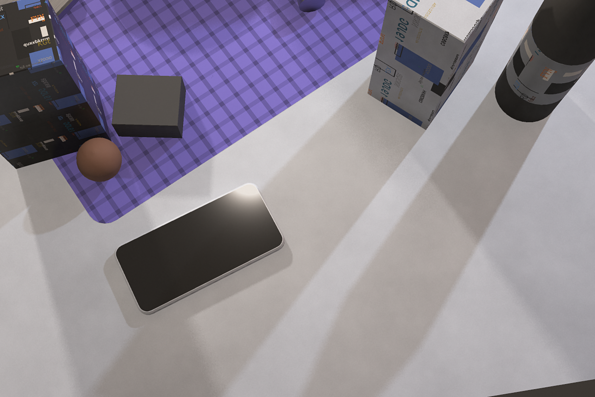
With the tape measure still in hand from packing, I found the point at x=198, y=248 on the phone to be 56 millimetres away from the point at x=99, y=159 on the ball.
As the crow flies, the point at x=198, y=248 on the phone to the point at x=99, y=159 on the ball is 56 millimetres.
